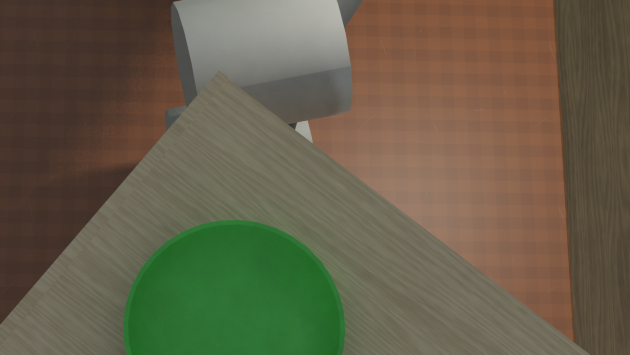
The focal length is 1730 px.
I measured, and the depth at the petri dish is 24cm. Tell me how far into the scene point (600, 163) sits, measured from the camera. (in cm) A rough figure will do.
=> Approximately 263cm.
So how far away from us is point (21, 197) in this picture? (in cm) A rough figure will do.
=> Approximately 162cm.
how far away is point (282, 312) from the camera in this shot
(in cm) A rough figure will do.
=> Approximately 108cm.
